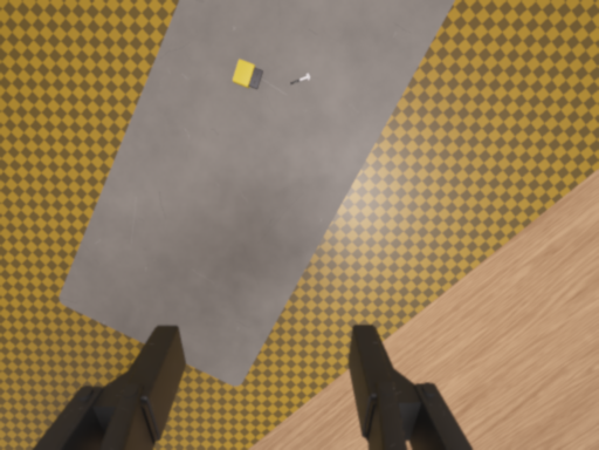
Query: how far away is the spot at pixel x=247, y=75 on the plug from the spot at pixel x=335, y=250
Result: It comes to 21.8 cm.
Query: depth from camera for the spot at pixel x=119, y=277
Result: 39.4 cm, roughly.
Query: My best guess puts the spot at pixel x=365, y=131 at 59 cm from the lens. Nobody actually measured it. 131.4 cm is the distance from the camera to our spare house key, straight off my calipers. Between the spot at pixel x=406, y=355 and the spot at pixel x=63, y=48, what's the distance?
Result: Around 117.1 cm.
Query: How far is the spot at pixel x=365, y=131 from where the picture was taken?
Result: 35.6 cm, roughly.
